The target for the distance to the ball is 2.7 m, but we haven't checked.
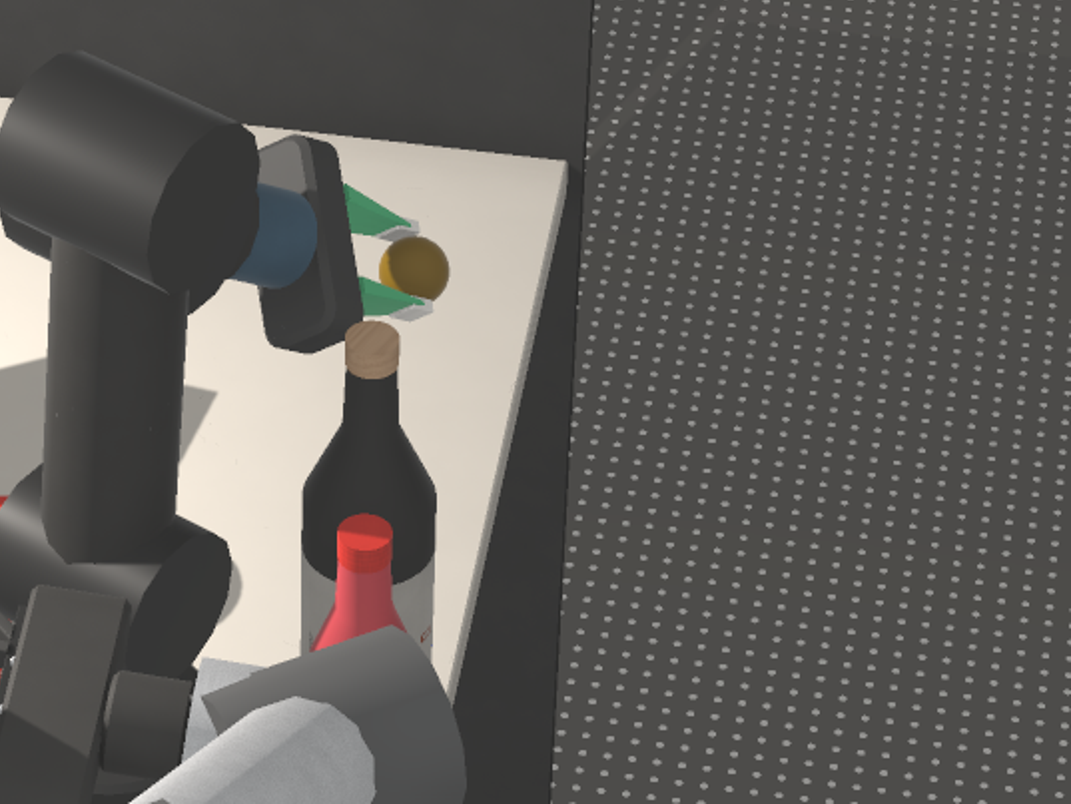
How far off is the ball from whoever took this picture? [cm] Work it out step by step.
Real span ≈ 4.2 cm
Edges: (381, 257), (448, 274)
Span in the image = √((448 - 381)² + (274 - 257)²) = 69 px
Focal length ≈ 4790 px
Distance = focal length · real span / span in the image = 4790 · 4.2 / 69 = 291.6 cm
